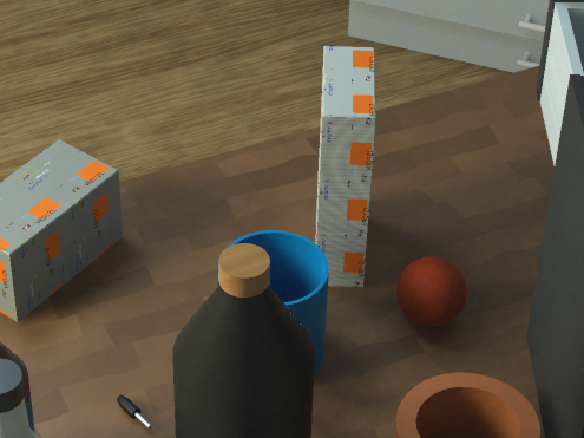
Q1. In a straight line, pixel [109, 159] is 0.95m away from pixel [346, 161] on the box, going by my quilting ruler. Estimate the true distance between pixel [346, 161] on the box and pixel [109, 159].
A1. I get 0.95m.

